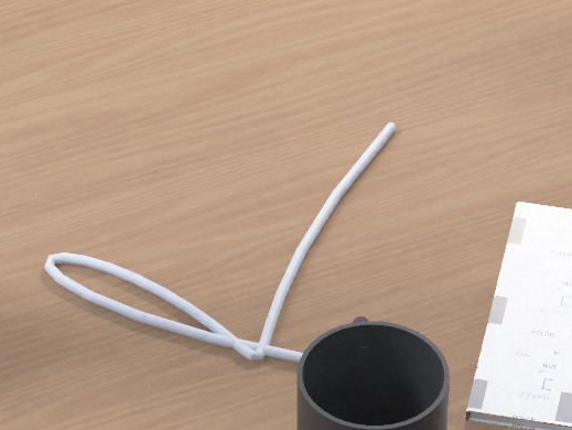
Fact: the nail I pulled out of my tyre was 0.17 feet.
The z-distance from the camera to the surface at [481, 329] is 7 feet.
